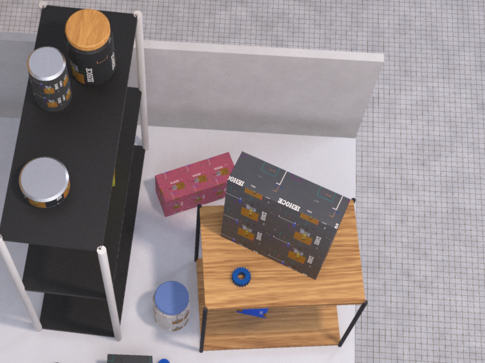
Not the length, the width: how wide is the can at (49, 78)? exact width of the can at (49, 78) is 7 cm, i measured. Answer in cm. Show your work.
Actual size: about 7.0 cm (as stated)
No estimate is needed, so the answer is 7.0 cm.
